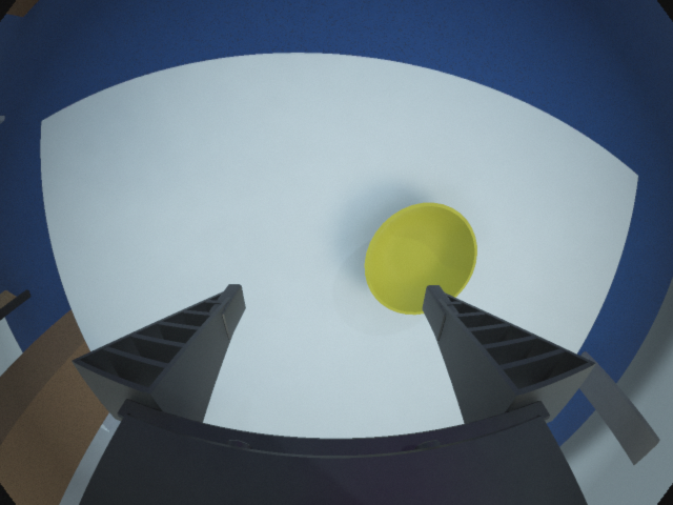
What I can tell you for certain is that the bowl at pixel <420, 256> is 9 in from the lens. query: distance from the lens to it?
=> Measured from the camera, the bowl at pixel <420, 256> is 9 in away.
